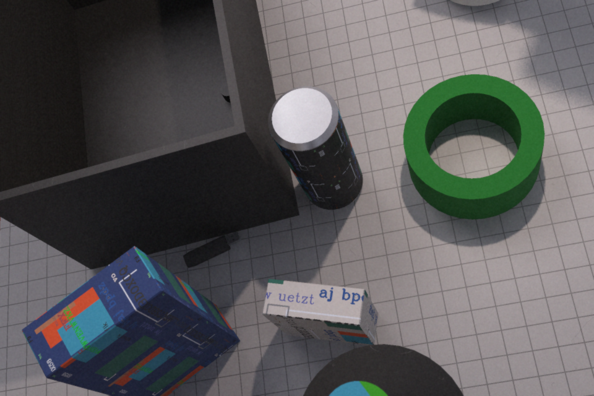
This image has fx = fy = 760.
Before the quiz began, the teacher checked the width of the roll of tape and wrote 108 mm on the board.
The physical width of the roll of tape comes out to 108 mm.
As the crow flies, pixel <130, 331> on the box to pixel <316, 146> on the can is 182 mm.
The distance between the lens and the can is 550 mm.
